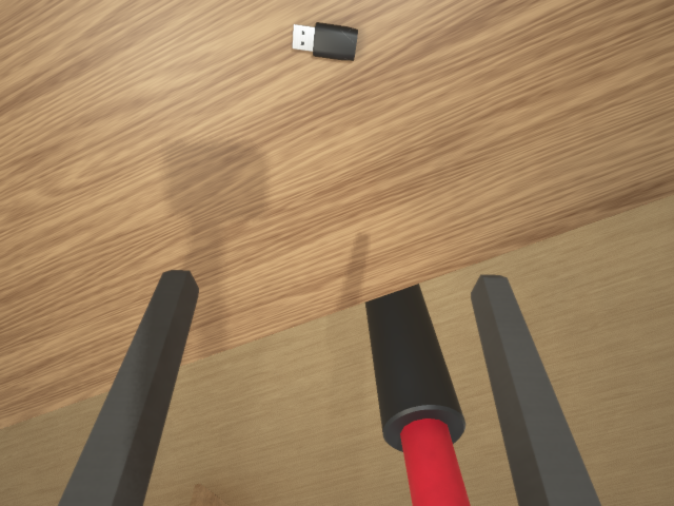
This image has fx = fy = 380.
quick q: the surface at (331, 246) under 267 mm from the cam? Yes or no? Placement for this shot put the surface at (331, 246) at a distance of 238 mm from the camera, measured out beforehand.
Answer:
yes
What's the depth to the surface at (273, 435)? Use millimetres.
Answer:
~1659 mm
